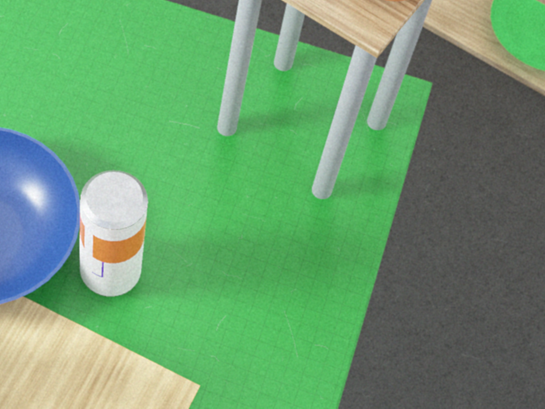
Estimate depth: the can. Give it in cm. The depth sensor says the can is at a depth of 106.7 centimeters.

106.7 centimeters, going by the figure you gave.

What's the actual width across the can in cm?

5.1 centimeters wide.

